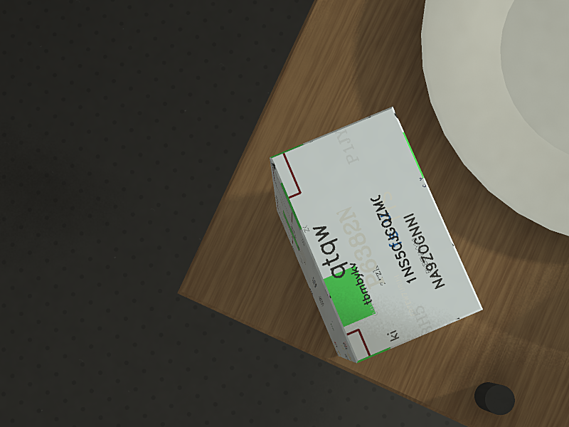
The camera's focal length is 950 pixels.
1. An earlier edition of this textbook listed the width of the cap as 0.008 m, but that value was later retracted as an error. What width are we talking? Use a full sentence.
The span of the cap from edge to edge is 0.015 m.
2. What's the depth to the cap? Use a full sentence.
Measured from the camera, the cap is 0.513 m away.
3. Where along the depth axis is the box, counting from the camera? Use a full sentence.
The box sits 0.388 m from the camera.
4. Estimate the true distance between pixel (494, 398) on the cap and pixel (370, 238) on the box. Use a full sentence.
The direct distance between pixel (494, 398) on the cap and pixel (370, 238) on the box works out to 0.172 m.
